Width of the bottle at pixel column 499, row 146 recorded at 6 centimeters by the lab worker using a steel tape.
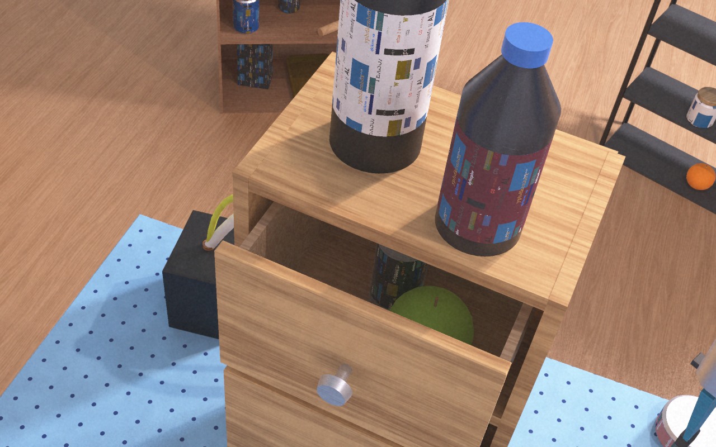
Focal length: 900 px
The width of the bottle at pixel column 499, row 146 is 6 centimeters.
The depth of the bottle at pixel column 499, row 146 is 54 centimeters.
